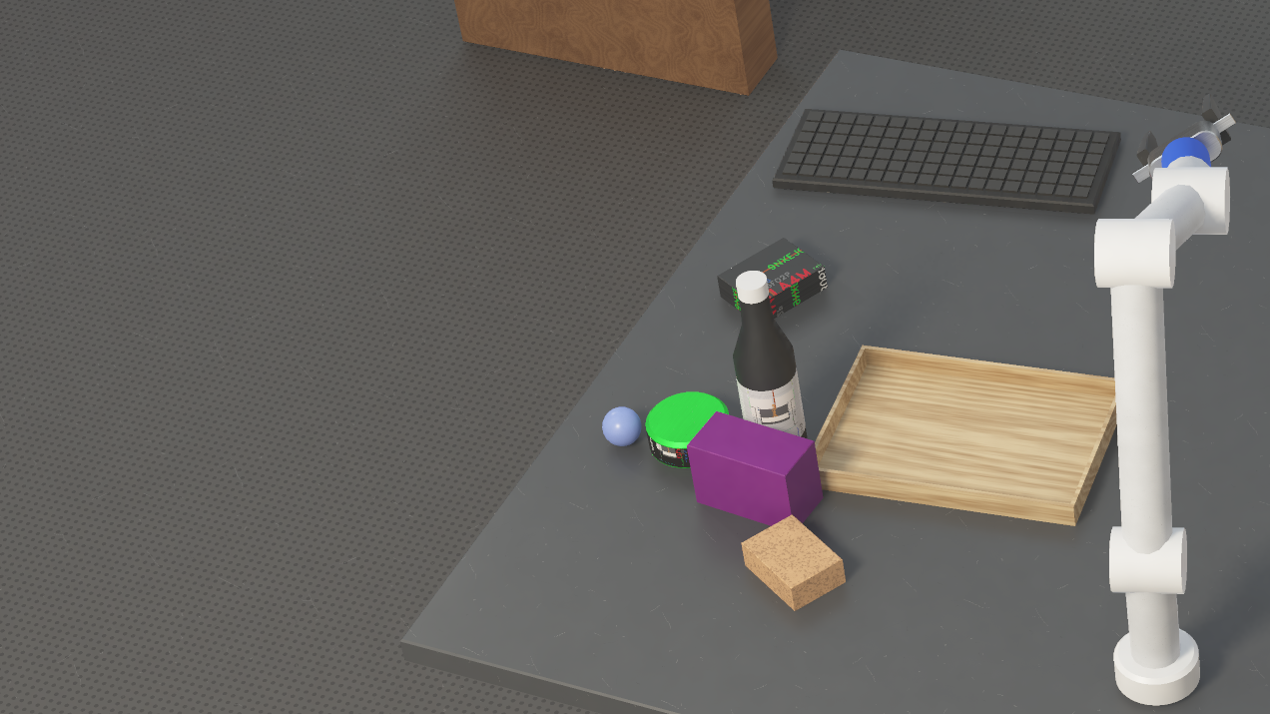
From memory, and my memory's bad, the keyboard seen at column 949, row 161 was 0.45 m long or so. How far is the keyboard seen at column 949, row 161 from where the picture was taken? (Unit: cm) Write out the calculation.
True size ≈ 35.8 cm
Endpoints: (787, 147), (1108, 173)
Apparent size = √((1108 - 787)² + (173 - 147)²) = 322 px
Focal length ≈ 3870 px
Distance = focal length × true size / apparent size = 3870 × 35.8 / 322 = 430.3 cm
